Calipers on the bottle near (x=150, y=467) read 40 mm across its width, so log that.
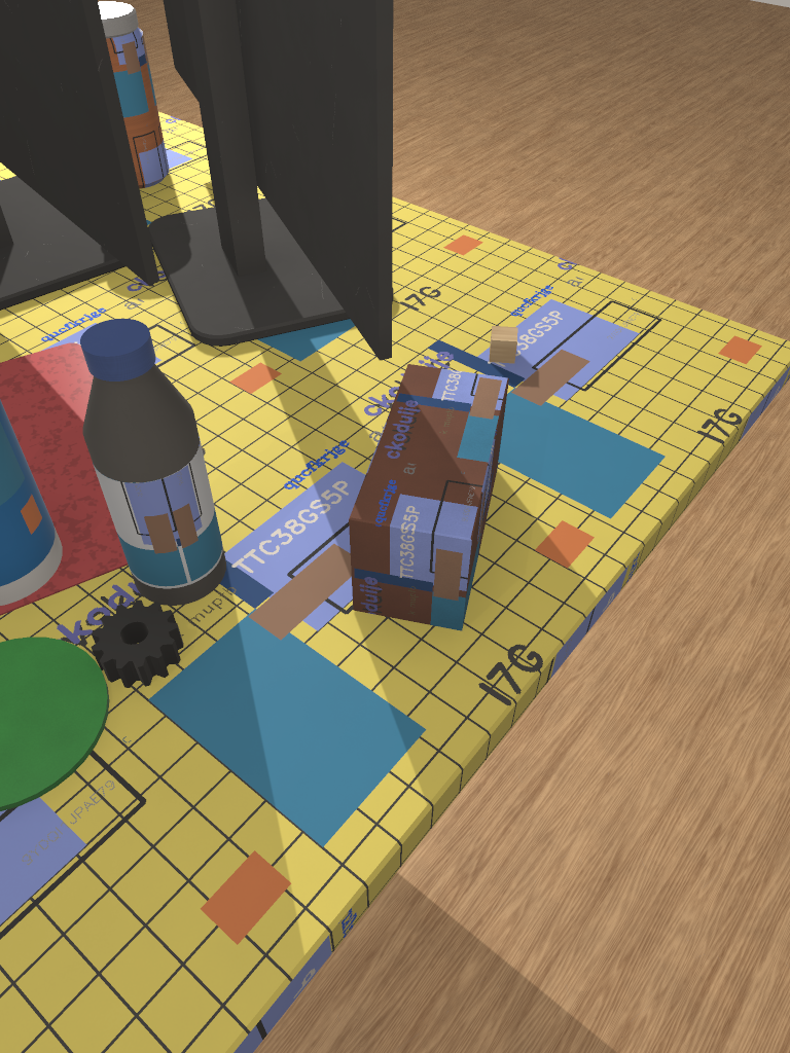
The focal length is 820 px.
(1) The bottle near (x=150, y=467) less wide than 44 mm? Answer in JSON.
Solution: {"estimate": true}
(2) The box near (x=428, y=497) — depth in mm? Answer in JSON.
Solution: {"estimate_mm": 322}
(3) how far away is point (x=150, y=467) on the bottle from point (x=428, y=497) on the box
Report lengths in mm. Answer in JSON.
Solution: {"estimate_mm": 106}
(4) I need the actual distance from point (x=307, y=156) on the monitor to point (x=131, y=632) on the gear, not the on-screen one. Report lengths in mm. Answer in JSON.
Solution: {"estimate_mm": 238}
